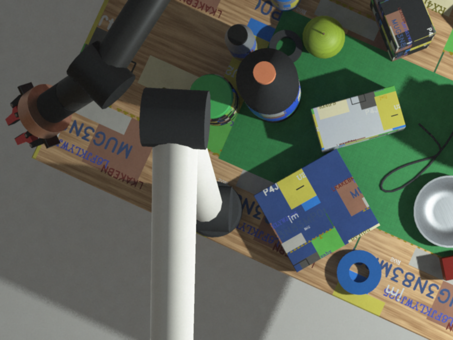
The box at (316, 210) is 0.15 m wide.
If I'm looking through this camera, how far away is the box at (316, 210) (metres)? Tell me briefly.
2.04 m.

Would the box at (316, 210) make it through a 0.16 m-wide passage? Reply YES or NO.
YES

